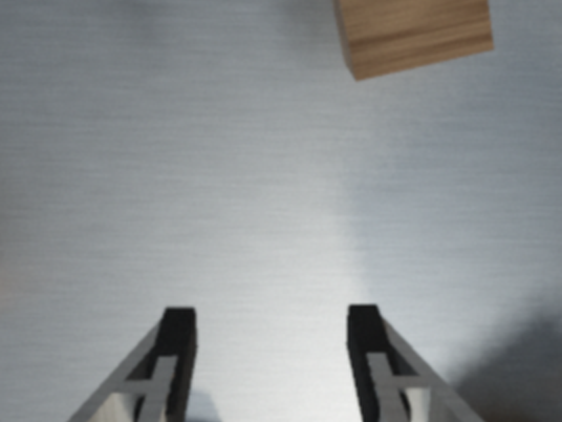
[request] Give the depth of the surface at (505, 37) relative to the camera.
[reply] about 0.16 m
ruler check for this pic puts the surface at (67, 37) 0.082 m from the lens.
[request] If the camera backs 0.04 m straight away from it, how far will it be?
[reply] 0.122 m
